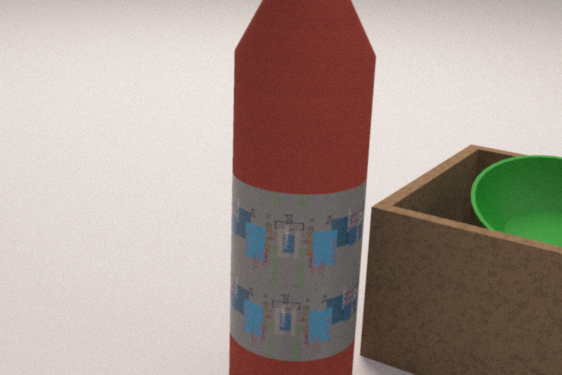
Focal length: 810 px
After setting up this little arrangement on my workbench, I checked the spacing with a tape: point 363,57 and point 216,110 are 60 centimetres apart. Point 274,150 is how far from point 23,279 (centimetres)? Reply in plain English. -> Going straight from point 23,279 to point 274,150 covers 24 centimetres.
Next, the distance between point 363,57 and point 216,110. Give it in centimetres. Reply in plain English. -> Point 363,57 and point 216,110 are 60 centimetres apart.
